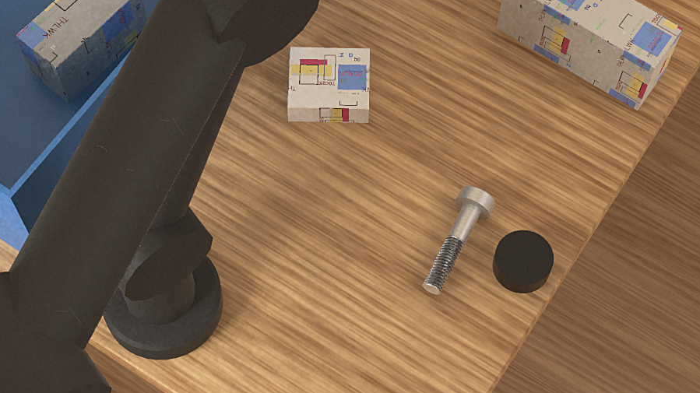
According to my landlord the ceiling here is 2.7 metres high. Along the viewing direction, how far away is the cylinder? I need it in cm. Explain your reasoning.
Actual size ≈ 5.5 cm
Endpoints: (495, 252), (549, 270)
Apparent size = √((549 - 495)² + (270 - 252)²) = 57 px
Focal length ≈ 1370 px
Distance from the camera = focal length · actual size / apparent size = 1370 · 5.5 / 57 = 132.2 cm
